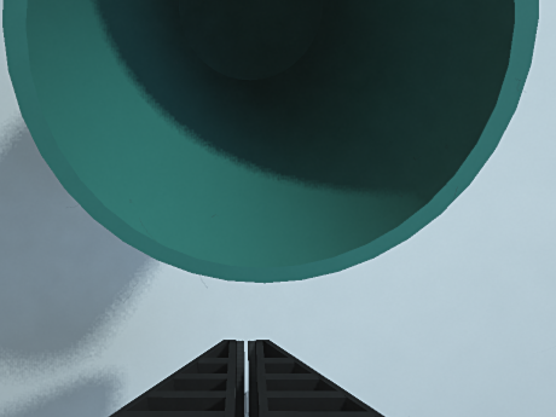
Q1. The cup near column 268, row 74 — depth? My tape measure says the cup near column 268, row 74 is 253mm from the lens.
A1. 253mm

